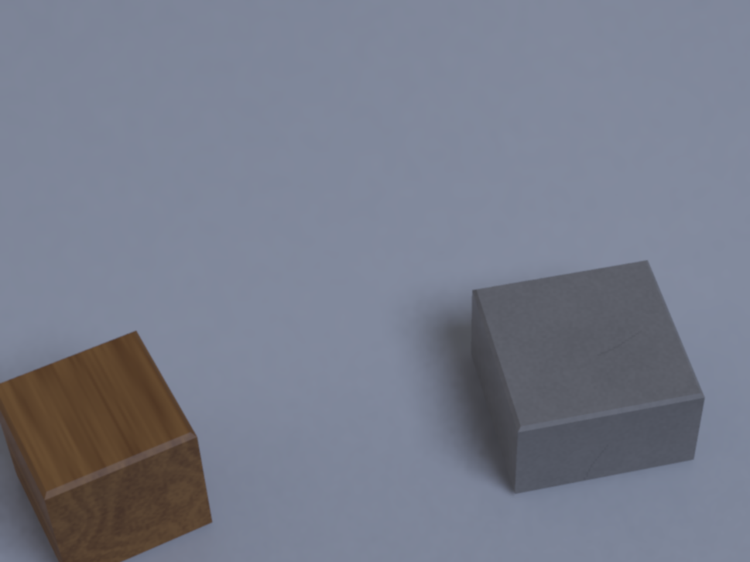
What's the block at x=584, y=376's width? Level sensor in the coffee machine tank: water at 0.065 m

0.038 m

